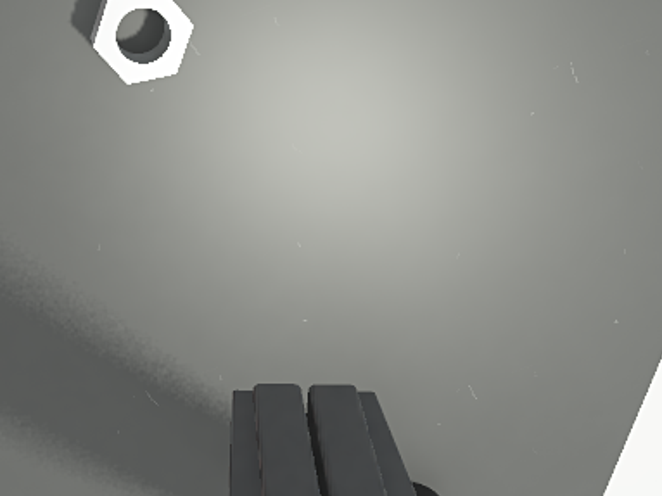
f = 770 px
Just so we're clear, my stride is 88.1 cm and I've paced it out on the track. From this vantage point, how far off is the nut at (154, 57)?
Around 33 cm.
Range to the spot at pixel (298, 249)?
The depth is 41.8 cm.
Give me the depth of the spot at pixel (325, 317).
Maybe 44.5 cm.
